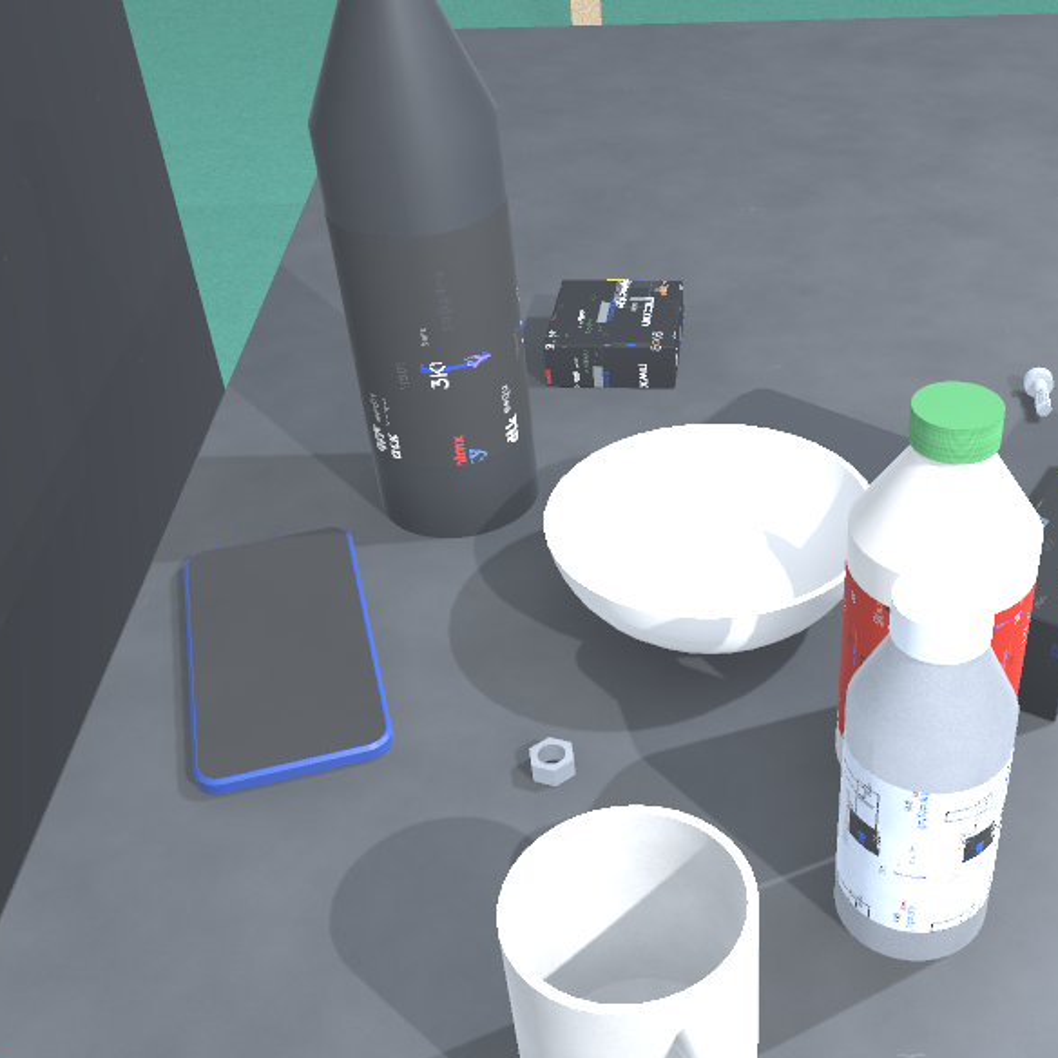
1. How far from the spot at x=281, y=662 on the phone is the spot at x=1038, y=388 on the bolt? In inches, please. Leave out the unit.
16
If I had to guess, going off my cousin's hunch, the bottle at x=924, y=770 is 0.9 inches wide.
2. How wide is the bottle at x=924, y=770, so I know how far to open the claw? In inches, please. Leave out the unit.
2
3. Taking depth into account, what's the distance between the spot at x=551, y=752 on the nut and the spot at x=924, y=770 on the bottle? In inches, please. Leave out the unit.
7
